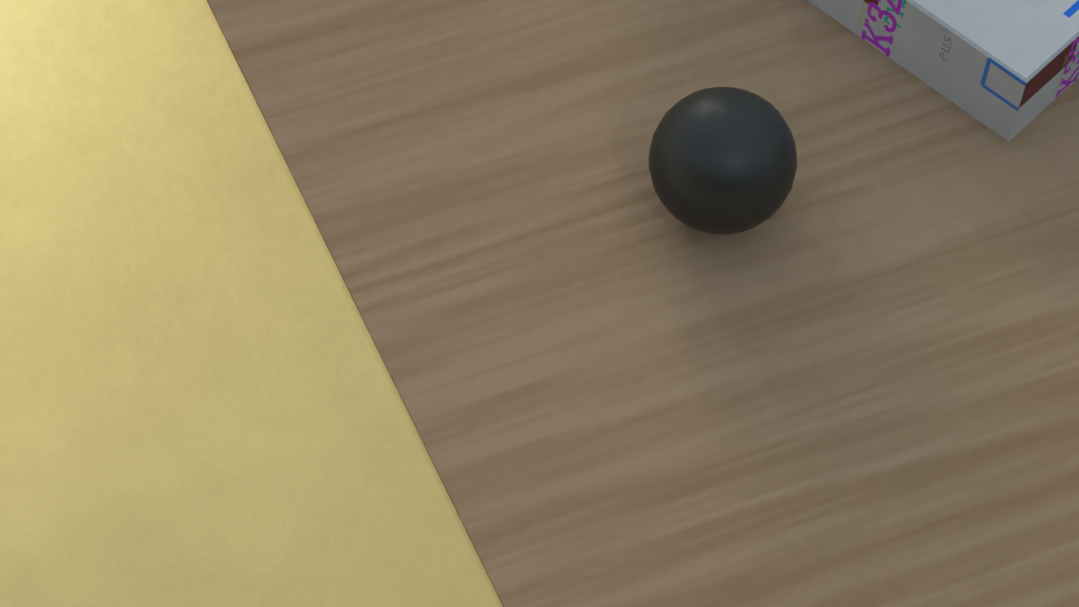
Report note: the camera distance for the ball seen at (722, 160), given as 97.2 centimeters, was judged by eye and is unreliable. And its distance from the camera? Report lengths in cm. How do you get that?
Real size ≈ 3.9 cm
Edge pixels: (649, 161), (796, 161)
Apparent size = 796 - 649 = 147 px
Focal length ≈ 2930 px
Depth = focal length · real size / apparent size = 2930 · 3.9 / 147 = 77.7 cm
